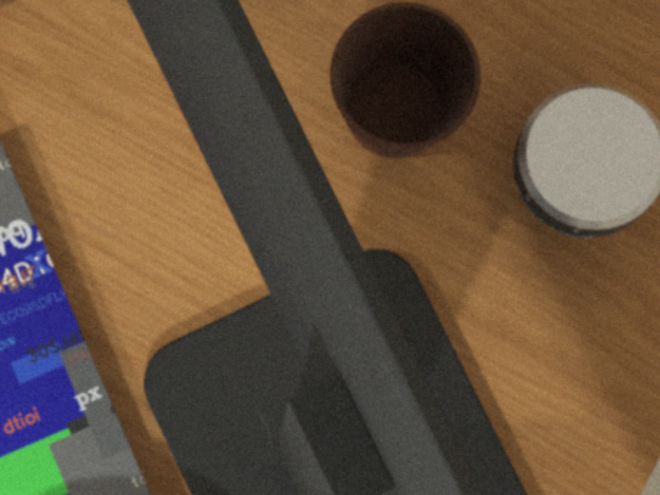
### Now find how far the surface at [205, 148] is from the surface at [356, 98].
Approximately 185 millimetres.

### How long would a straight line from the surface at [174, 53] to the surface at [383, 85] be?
Approximately 261 millimetres.

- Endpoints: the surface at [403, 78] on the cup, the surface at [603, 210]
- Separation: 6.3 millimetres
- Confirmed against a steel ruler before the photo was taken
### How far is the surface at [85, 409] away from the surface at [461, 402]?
Approximately 212 millimetres.

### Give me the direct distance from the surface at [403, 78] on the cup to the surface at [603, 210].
About 141 millimetres, going by the photo. Is 6.3 millimetres a typo?

